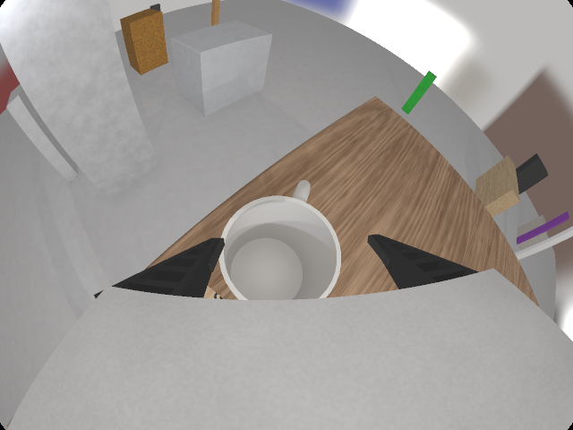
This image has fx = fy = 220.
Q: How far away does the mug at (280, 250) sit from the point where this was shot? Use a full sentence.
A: Measured from the camera, the mug at (280, 250) is 21 cm away.
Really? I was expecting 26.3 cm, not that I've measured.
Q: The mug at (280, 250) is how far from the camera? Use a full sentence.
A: In camera coordinates, the mug at (280, 250) has a depth of 21 cm.
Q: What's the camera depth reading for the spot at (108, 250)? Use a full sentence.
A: The distance from the camera to the spot at (108, 250) is 91.8 cm.
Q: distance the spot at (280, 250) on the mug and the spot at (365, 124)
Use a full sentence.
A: A straight line from the spot at (280, 250) on the mug to the spot at (365, 124) would be 25.3 cm long.
